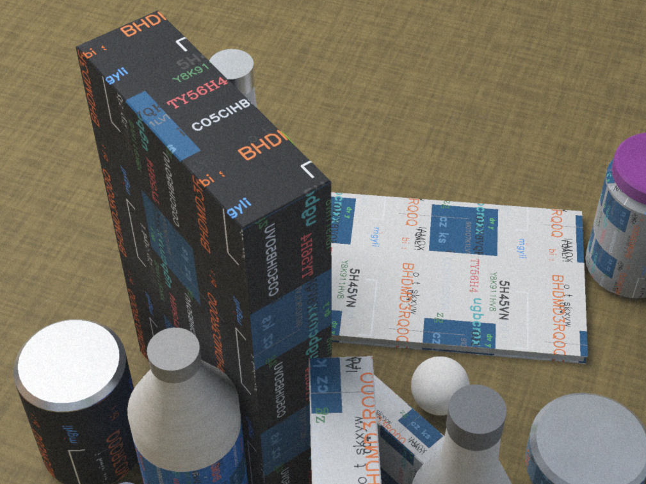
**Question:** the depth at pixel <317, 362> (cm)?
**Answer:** Roughly 69.8 centimeters from the viewpoint.

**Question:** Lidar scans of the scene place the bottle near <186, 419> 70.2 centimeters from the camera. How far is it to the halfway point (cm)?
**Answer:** That would be 35.1 centimeters.

